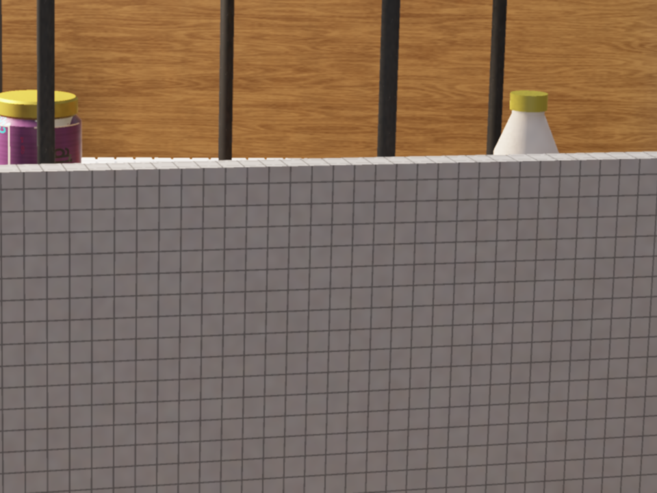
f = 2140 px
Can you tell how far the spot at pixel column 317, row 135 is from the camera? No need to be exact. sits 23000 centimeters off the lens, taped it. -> I think there's been a mix-up: it looks like 501 centimeters, not 23000 centimeters.
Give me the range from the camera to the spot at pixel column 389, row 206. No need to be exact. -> About 114 centimeters.
